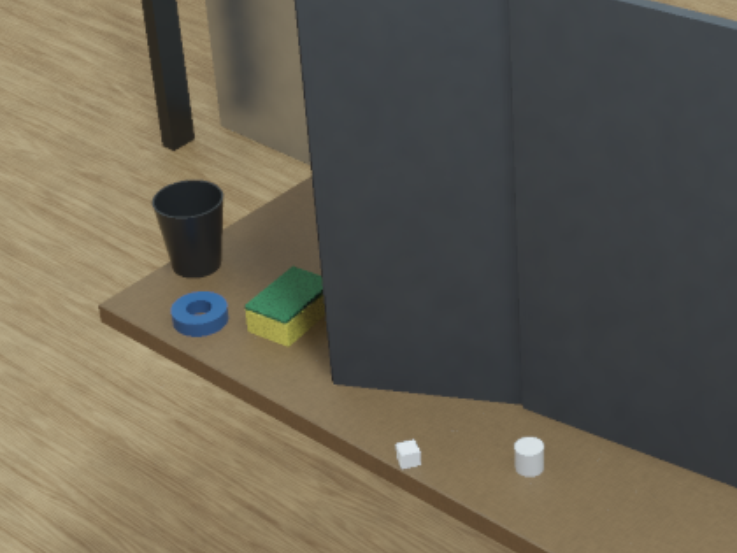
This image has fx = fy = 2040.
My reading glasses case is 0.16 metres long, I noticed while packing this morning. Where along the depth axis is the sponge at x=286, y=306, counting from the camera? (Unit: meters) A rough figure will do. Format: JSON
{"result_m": 2.5}
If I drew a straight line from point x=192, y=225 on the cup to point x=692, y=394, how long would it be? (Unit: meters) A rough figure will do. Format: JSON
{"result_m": 0.7}
